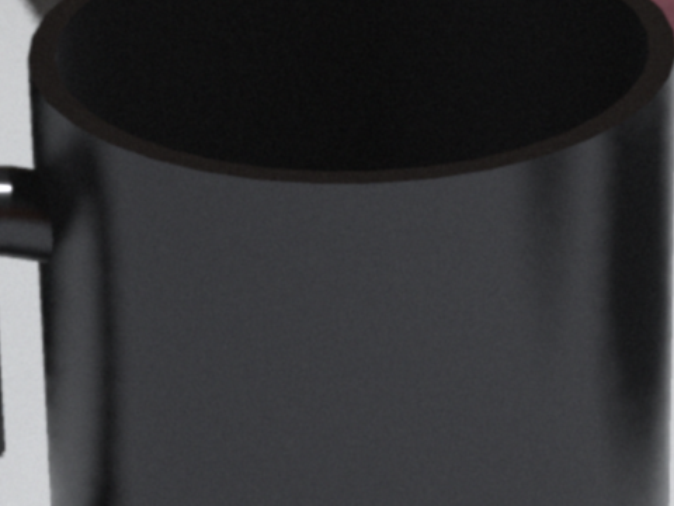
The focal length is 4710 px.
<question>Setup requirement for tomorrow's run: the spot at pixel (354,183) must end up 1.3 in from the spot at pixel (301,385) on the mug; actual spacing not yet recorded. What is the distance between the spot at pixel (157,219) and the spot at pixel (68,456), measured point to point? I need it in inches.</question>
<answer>I get 1.6 in.</answer>
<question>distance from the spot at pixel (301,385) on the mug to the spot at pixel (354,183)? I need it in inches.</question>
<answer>~1 in</answer>
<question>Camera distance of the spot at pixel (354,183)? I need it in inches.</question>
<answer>About 19 in.</answer>
